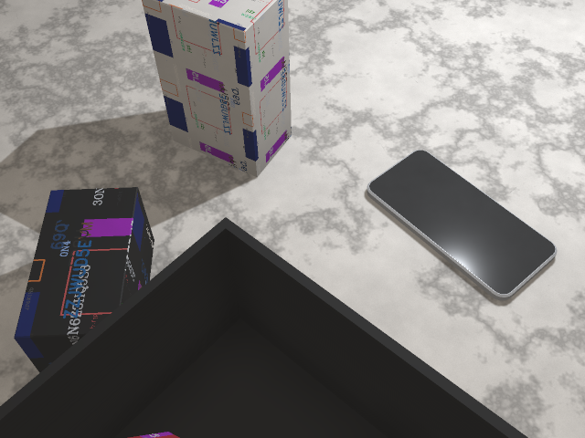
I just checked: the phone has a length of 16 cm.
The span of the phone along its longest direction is 16 cm.
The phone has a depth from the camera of 57.8 cm.
